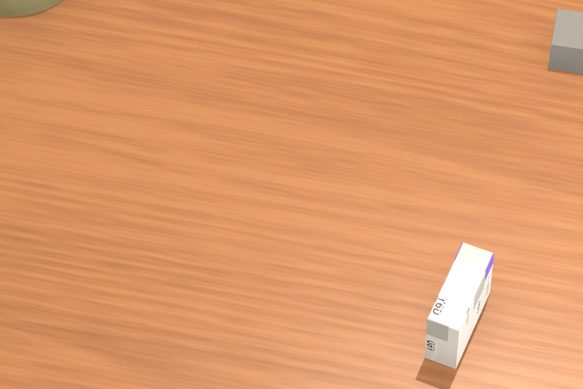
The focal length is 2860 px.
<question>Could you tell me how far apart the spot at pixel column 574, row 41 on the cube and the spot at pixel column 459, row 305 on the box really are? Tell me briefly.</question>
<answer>Estimated: 0.31m.</answer>
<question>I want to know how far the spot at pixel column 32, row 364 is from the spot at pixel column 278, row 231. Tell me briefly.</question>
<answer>Just about 0.25m.</answer>
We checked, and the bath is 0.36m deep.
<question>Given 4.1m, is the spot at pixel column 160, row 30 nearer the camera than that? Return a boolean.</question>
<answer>true</answer>
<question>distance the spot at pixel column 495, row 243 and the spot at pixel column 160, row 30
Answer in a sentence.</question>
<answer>They're about 0.38m apart.</answer>
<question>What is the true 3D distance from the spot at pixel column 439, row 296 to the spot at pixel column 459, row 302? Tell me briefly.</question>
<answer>Close to 0.02m.</answer>
